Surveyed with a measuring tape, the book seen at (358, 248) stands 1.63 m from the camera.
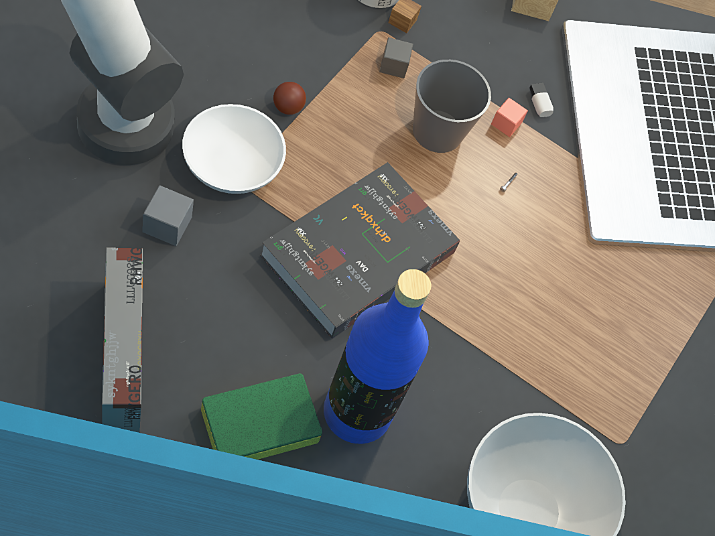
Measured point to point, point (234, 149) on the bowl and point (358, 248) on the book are 0.22 m apart.
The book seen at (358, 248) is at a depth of 1.63 m.
